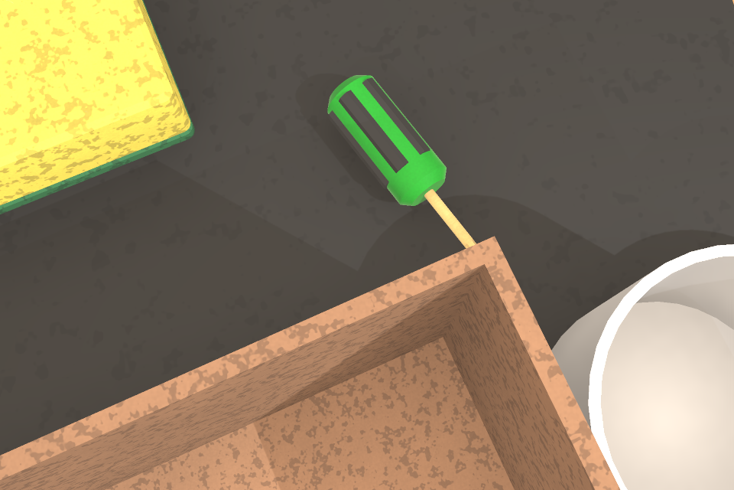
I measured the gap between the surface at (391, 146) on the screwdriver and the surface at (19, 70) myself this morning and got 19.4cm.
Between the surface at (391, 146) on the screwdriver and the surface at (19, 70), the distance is 19.4cm.
